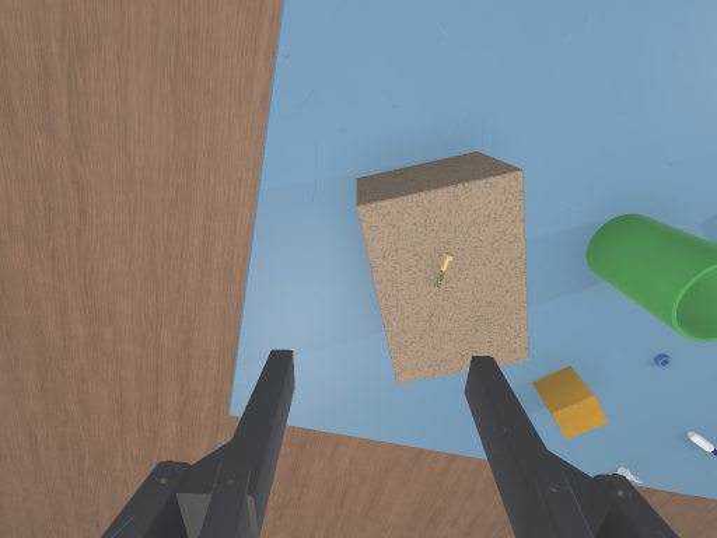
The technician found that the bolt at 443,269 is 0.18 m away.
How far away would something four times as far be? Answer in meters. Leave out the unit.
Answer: 0.72
